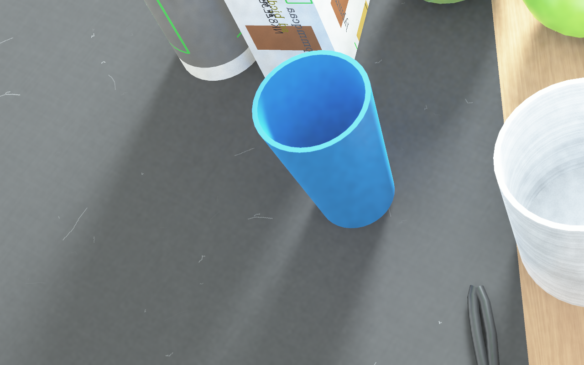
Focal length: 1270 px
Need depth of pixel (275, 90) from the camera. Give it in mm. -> approx. 712 millimetres
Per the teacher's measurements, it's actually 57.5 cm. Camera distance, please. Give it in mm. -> 575 millimetres
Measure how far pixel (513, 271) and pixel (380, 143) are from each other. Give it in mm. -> approx. 84 millimetres
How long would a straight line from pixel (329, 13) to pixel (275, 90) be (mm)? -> approx. 71 millimetres
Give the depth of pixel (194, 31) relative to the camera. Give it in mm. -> approx. 651 millimetres
